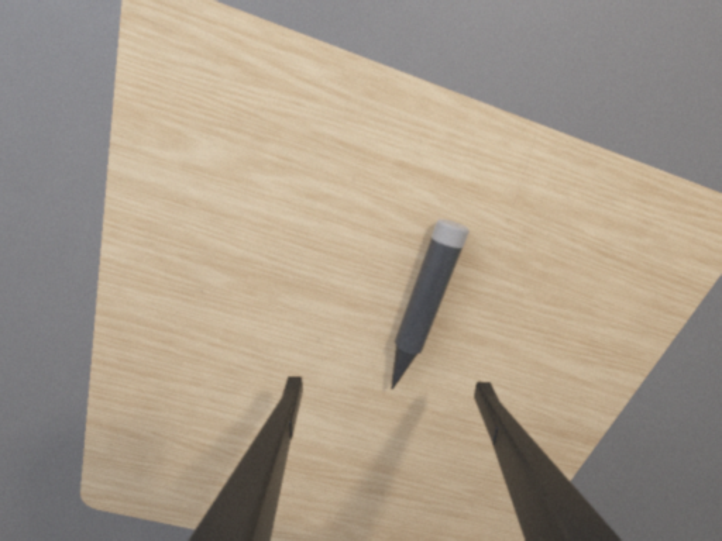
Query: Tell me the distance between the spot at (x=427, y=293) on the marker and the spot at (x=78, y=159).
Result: 0.188 m
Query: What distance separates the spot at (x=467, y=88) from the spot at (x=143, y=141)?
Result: 0.158 m
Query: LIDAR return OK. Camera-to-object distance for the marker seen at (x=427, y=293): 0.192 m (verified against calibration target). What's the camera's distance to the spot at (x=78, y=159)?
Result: 0.183 m
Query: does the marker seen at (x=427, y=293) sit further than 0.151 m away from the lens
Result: yes
